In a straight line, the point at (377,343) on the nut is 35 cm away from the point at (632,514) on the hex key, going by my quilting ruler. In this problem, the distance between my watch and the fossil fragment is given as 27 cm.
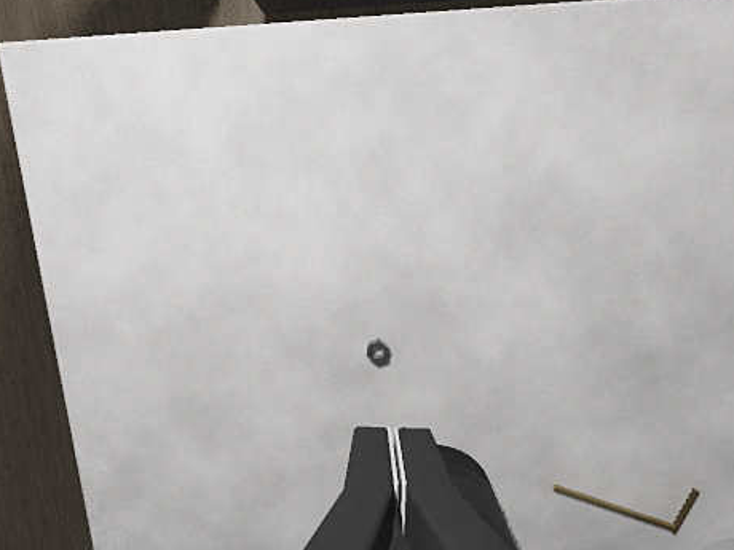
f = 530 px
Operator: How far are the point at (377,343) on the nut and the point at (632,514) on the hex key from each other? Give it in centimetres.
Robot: I get 35 cm.
